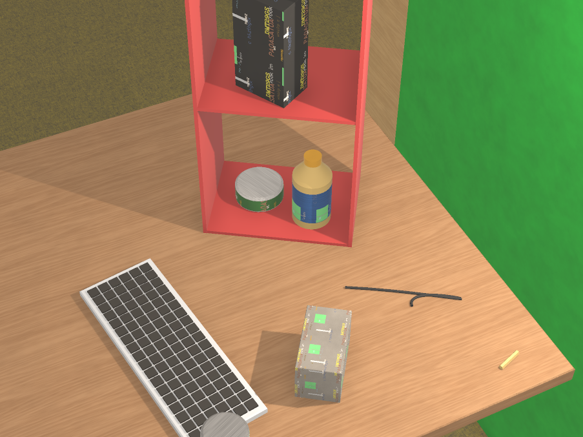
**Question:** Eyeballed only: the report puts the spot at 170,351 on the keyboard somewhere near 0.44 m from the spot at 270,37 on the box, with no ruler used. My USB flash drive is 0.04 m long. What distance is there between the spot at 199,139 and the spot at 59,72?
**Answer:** roughly 1.91 m

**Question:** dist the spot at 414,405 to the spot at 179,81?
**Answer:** About 2.05 m.

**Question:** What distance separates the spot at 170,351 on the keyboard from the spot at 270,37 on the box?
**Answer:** Straight line: 0.5 m.

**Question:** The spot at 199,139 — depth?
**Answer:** 1.72 m from the camera.

